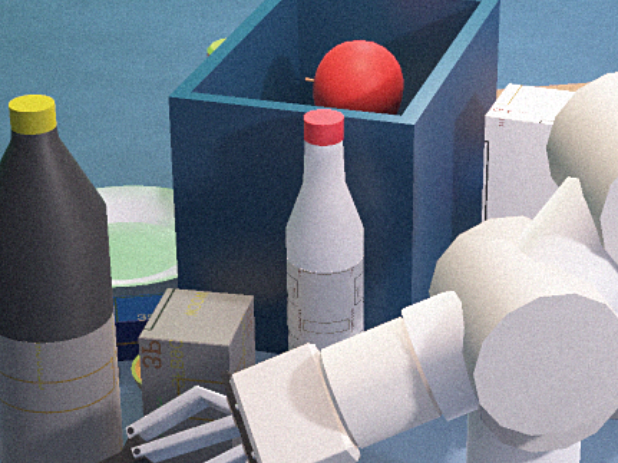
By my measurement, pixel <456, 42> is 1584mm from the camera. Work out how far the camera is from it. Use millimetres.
1584mm.
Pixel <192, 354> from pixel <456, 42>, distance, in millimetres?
Around 410mm.
